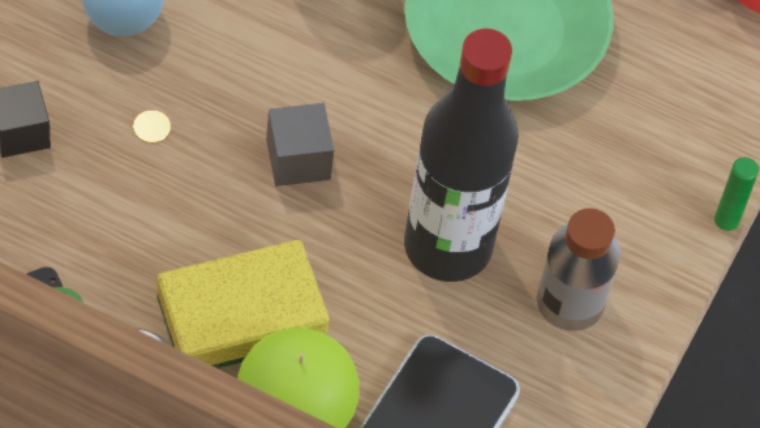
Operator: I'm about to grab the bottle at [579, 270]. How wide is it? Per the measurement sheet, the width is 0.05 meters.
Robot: 0.05 meters
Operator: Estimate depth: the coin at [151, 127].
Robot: 2.18 meters
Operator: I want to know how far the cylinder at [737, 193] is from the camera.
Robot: 2.1 meters
